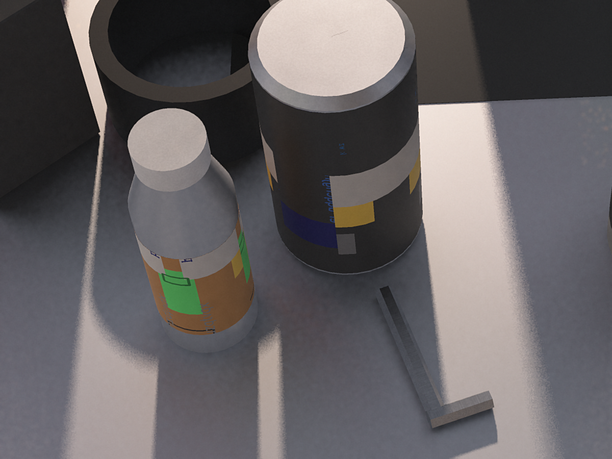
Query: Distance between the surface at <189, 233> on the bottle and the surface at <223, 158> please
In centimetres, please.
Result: Approx. 13 cm
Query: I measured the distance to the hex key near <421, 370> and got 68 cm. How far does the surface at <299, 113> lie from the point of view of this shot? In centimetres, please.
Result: Approx. 62.7 cm
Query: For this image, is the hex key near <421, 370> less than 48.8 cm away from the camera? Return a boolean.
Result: False
